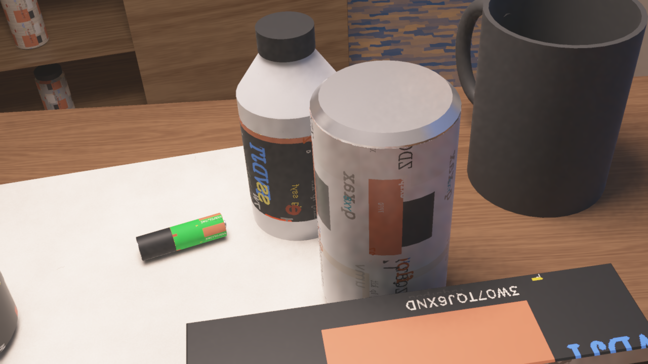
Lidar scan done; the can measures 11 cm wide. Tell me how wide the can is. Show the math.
True size = 11.0 cm (as stated)
So the width is 11.0 cm.
